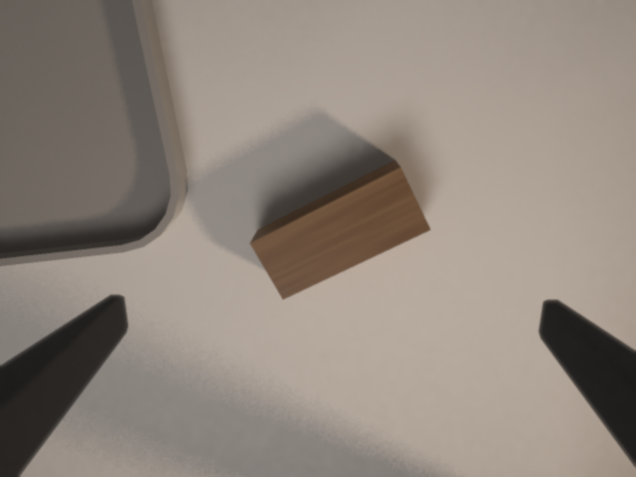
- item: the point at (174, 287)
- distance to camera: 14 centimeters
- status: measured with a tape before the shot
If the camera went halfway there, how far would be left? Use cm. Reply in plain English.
Going by the figure you gave, it's 7 centimeters.
